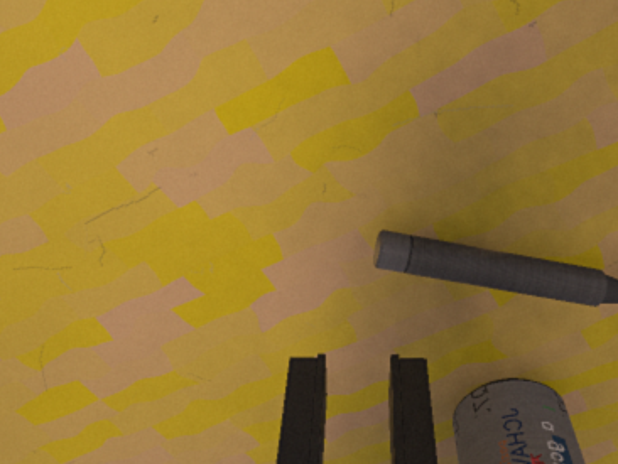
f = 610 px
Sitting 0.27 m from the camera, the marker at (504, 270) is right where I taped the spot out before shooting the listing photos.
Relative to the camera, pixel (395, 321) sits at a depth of 0.314 m.
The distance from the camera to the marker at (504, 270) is 0.27 m.
